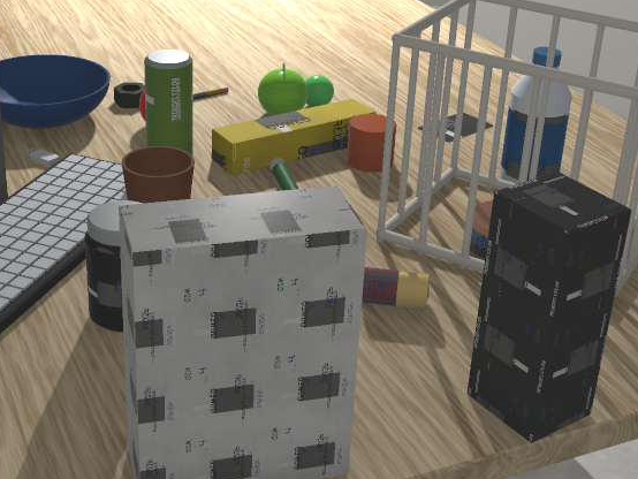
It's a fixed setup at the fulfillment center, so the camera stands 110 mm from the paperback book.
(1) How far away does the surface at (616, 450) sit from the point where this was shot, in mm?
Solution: 2196 mm
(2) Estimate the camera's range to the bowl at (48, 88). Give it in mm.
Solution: 1437 mm
